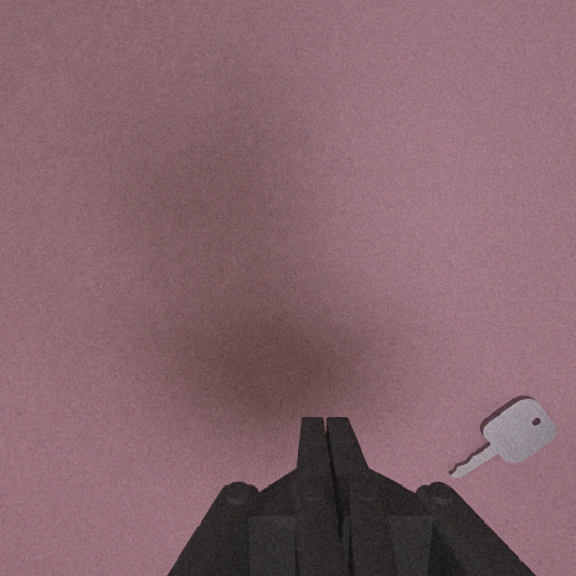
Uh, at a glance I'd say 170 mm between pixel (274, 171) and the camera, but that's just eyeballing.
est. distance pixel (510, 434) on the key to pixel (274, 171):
154 mm
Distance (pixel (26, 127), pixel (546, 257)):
204 mm
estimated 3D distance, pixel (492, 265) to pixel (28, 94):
186 mm
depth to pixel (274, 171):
146 mm
